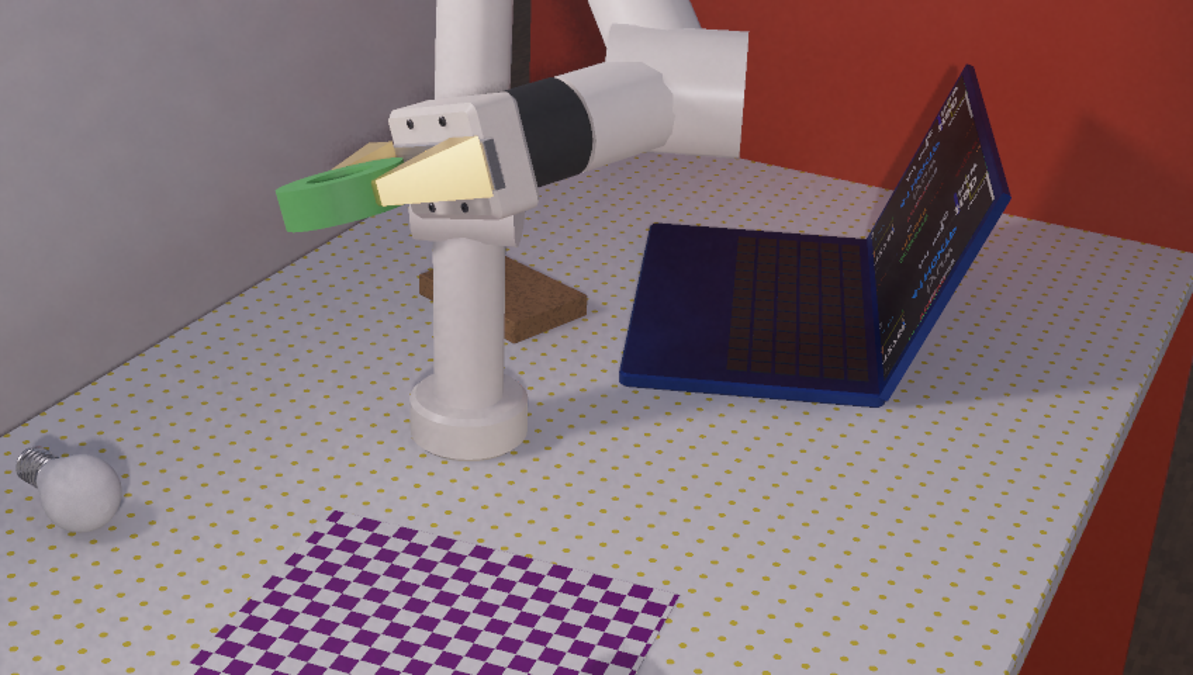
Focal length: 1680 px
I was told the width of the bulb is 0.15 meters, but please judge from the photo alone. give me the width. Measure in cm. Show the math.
Distance from the camera: about 109.4 cm
Edges: (60, 527), (73, 456)
Size in the image = sqrt((73 - 60)^2 + (527 - 456)^2) = 72 px
Actual size = distance from the camera * size in the image / focal length = 109.4 * 72 / 1680 = 4.7 cm
